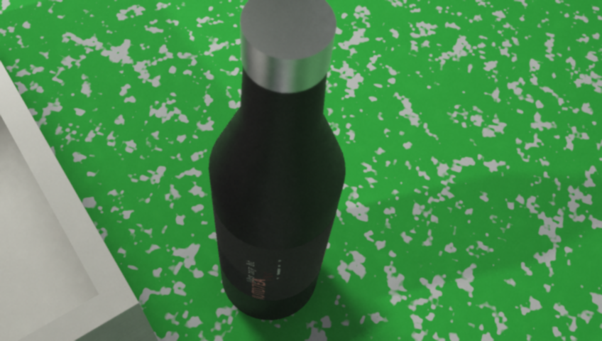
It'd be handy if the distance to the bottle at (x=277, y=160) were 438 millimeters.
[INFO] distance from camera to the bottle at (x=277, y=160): 242 millimeters
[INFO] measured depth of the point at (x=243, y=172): 252 millimeters
